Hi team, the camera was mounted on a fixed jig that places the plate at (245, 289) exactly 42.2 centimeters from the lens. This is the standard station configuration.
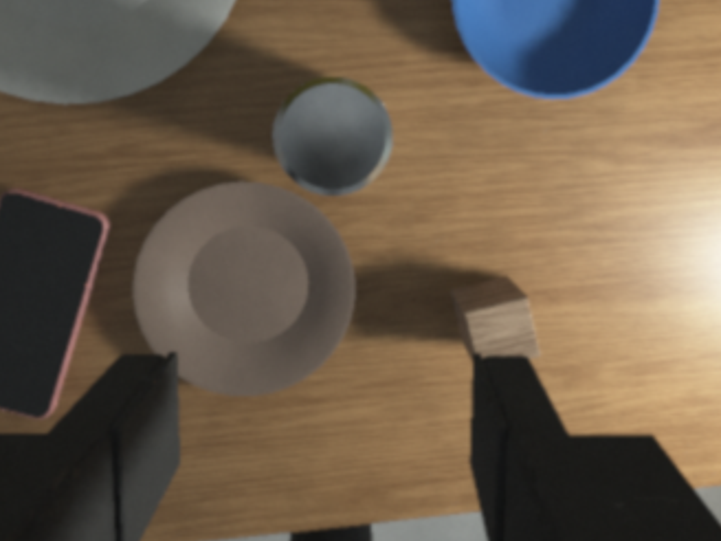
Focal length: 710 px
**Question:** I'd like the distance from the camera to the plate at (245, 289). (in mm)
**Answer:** 422 mm

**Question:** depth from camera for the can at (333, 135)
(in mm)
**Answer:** roughly 309 mm

